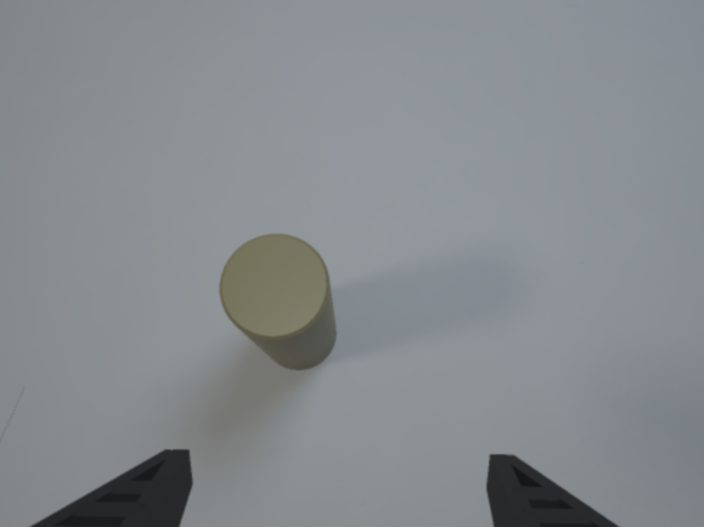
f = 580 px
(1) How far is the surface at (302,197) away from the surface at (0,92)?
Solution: 0.138 meters
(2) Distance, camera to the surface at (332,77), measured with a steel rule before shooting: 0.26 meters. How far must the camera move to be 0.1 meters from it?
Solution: 0.16 meters
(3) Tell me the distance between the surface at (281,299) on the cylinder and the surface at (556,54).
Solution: 0.19 meters
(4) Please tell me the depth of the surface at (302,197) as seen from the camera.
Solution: 0.244 meters
